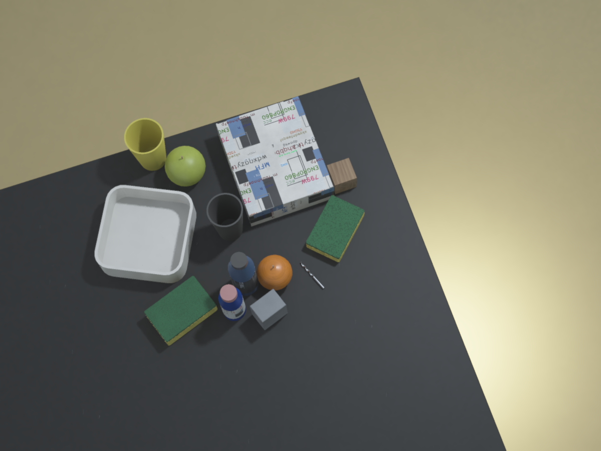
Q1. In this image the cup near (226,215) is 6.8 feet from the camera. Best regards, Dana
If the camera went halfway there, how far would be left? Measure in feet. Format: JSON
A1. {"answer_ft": 3.4}

